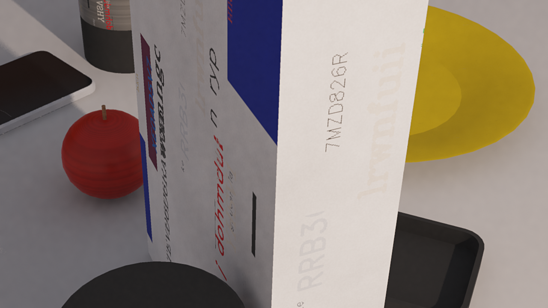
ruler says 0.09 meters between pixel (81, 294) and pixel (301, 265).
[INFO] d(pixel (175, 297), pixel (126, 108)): 0.354 meters.
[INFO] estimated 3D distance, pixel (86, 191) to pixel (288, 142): 0.304 meters.
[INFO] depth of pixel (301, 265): 0.335 meters.
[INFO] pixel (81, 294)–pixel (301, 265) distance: 0.09 meters.
